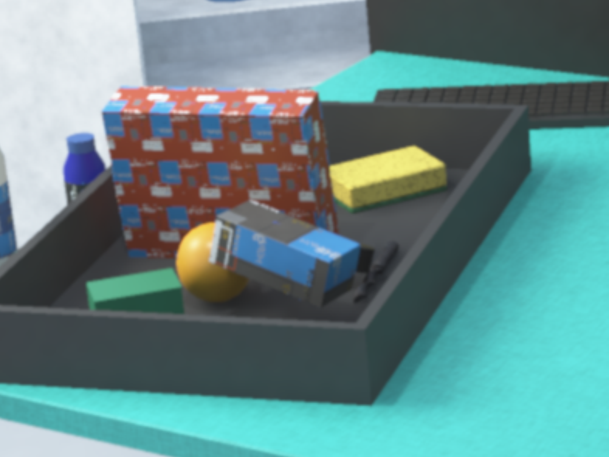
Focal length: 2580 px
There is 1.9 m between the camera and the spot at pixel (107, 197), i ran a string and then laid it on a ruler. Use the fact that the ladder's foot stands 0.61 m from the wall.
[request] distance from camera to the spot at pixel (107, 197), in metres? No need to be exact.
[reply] 1.9 m
